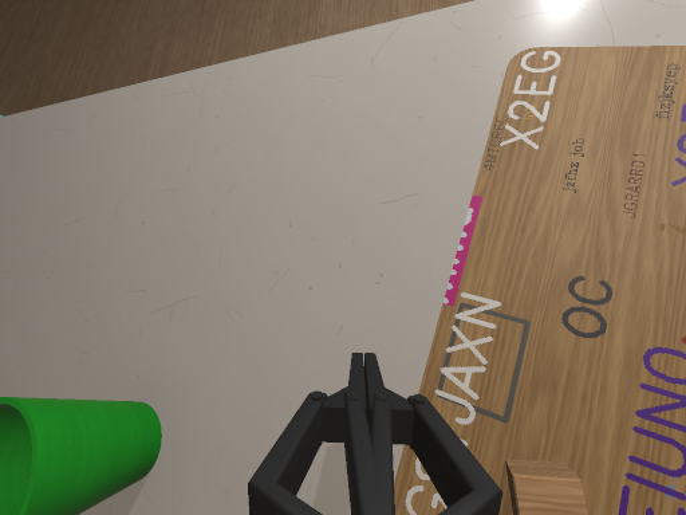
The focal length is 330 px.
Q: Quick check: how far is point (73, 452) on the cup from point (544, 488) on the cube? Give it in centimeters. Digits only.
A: 21.6
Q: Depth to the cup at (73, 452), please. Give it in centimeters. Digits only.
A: 16.5
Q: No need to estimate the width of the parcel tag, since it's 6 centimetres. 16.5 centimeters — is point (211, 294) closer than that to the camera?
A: nope
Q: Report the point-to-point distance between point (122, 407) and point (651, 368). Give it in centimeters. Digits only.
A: 28.9
